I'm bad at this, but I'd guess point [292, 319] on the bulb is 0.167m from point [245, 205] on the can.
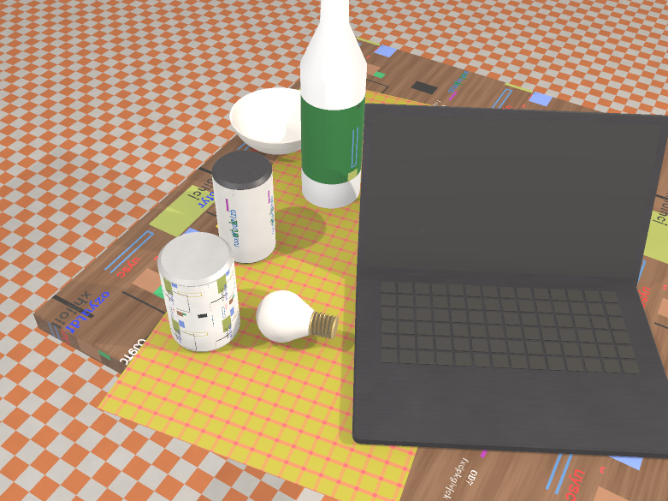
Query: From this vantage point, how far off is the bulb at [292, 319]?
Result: About 0.766m.
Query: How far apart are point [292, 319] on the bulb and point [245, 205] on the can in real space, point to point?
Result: About 0.138m apart.
